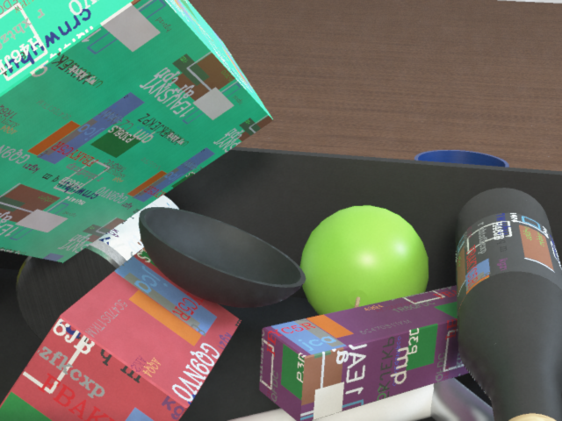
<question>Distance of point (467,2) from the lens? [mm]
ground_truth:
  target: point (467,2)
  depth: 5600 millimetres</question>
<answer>5600</answer>
